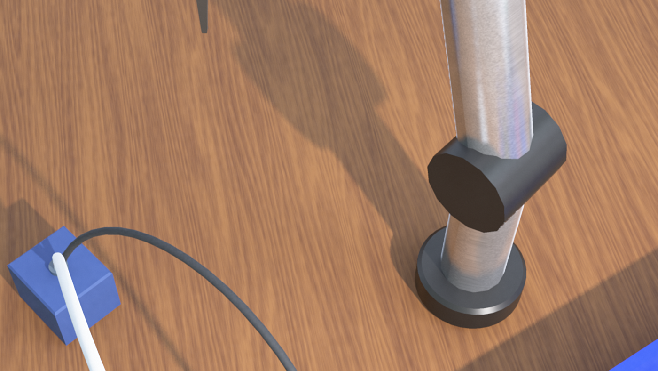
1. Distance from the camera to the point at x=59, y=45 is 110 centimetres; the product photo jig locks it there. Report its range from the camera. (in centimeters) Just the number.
110
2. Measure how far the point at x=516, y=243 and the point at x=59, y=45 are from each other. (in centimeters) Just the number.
52.5
